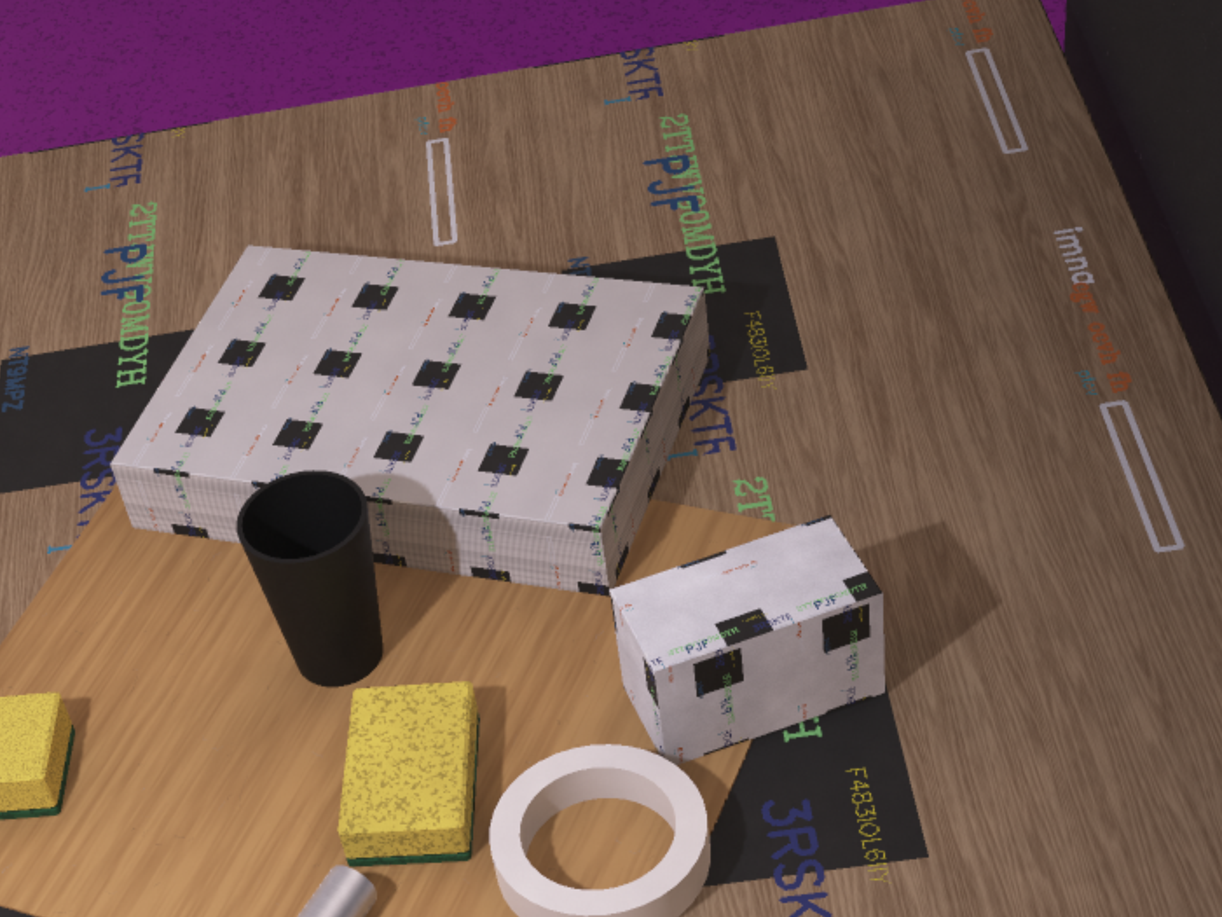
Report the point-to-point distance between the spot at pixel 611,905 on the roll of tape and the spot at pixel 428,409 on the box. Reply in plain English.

Somewhere around 13.8 inches.

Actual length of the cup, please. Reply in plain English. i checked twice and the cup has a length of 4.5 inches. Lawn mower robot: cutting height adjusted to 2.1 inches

4.5 inches.

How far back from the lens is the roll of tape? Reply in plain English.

The depth is 41.8 inches.

